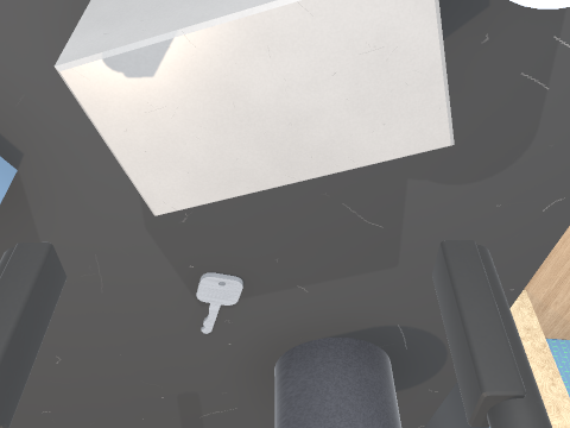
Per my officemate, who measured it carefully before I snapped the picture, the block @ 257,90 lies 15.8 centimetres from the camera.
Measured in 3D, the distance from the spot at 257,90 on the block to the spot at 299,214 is 12.3 centimetres.
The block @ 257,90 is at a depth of 15.8 centimetres.
